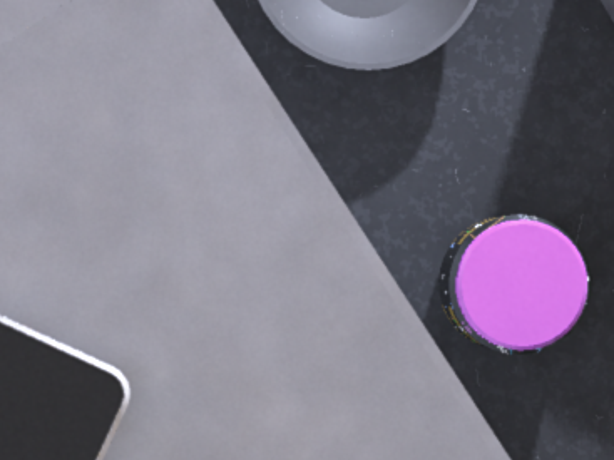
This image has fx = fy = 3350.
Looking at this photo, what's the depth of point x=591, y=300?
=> 171 cm
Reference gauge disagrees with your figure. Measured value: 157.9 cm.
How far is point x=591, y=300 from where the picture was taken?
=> 157.9 cm
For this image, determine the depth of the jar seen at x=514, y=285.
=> 148.8 cm
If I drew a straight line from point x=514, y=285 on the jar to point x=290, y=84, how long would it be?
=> 16.2 cm
